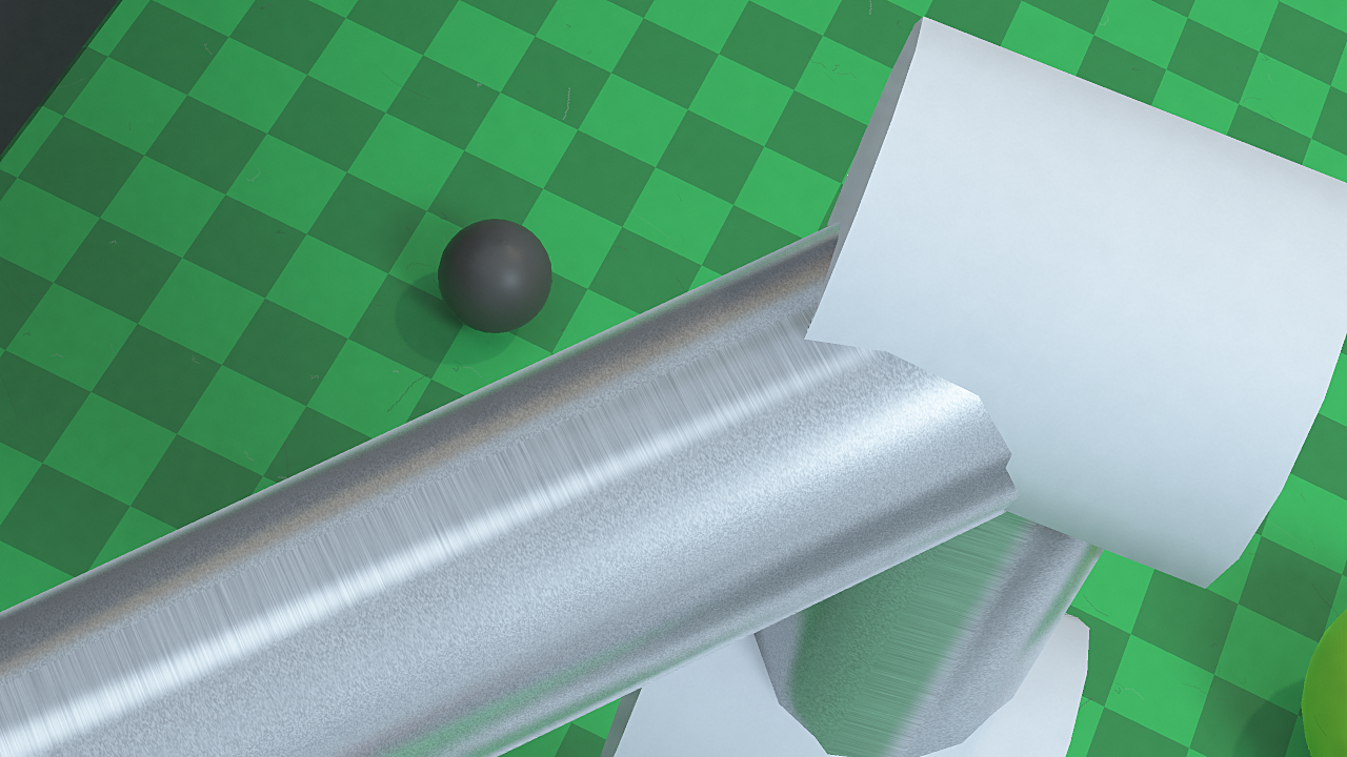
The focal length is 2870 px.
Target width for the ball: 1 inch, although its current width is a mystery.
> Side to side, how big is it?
1.3 inches
